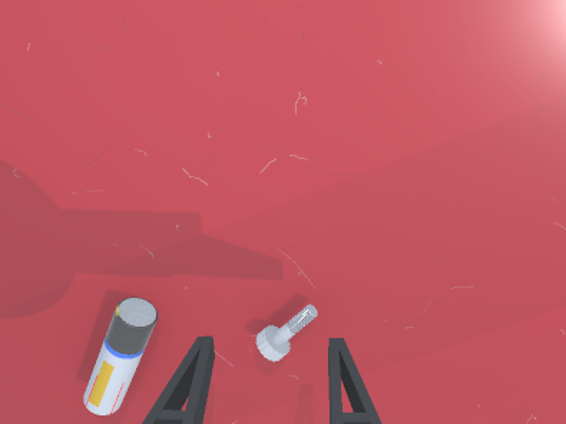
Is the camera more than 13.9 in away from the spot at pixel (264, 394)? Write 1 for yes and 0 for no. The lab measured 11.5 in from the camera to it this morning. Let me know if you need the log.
0.

